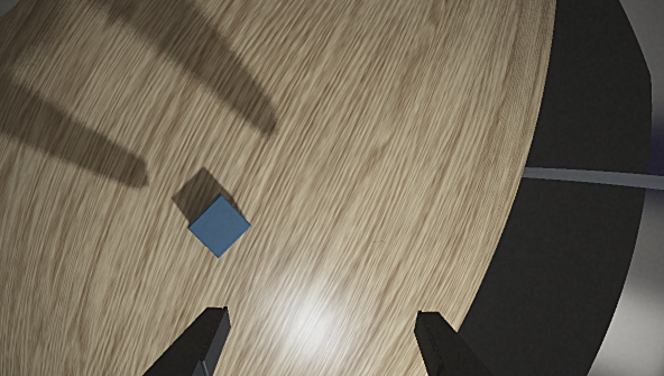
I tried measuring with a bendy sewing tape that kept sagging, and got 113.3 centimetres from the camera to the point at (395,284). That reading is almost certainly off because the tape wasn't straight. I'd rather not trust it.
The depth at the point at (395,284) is 25.3 centimetres.
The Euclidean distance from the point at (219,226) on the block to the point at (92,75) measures 13.4 centimetres.
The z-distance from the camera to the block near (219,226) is 17.7 centimetres.
